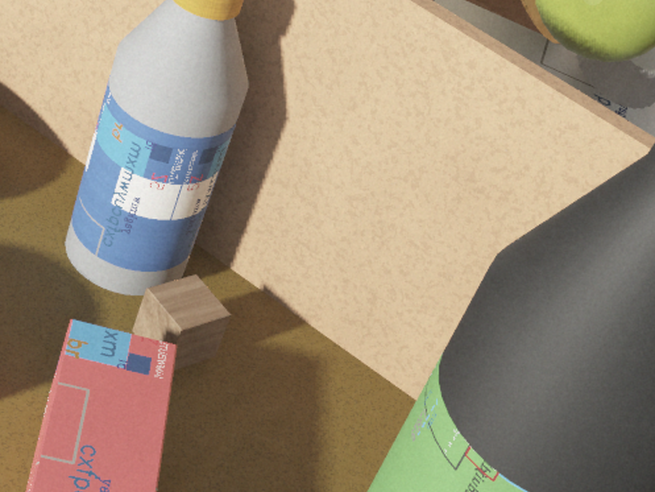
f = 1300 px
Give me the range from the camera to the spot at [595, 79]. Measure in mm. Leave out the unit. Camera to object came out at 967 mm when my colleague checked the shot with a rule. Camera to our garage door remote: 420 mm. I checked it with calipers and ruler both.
967
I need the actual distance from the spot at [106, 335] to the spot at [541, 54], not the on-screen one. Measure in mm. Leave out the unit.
477
